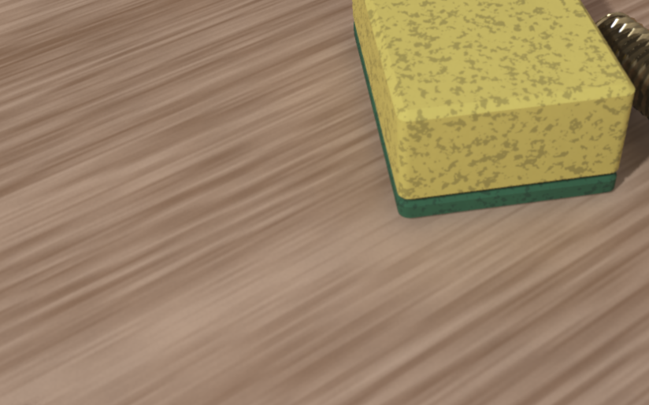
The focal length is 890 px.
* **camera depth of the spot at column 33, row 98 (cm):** 28.2
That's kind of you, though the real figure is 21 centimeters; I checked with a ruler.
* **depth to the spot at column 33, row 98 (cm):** 21
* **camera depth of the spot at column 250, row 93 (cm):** 20.6
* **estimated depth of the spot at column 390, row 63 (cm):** 16.7
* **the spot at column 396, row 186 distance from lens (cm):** 17.1
